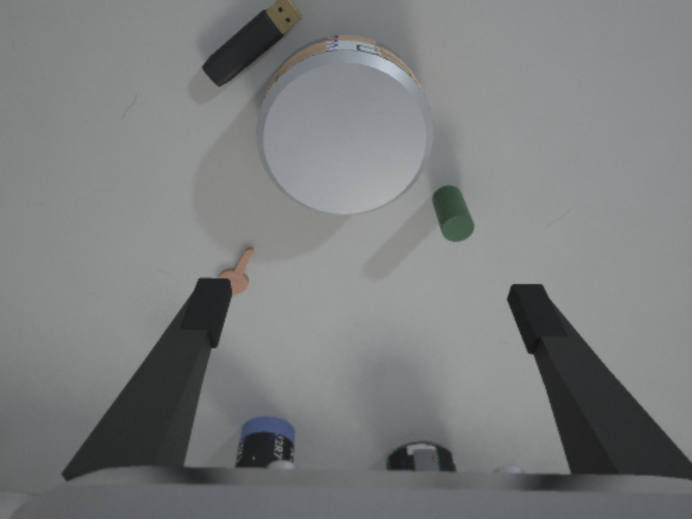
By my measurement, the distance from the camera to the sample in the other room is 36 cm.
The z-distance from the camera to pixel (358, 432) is 43.9 cm.
